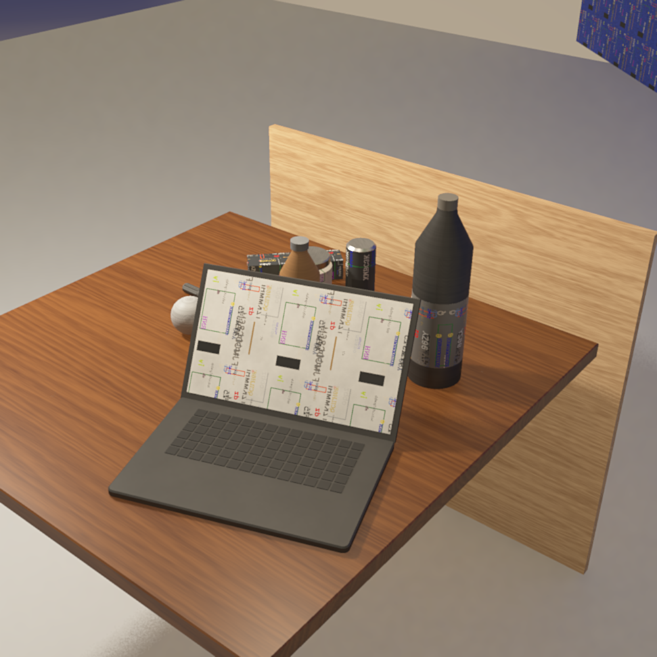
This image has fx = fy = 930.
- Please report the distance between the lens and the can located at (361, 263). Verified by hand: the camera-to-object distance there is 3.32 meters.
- You said it's 3.32 meters.
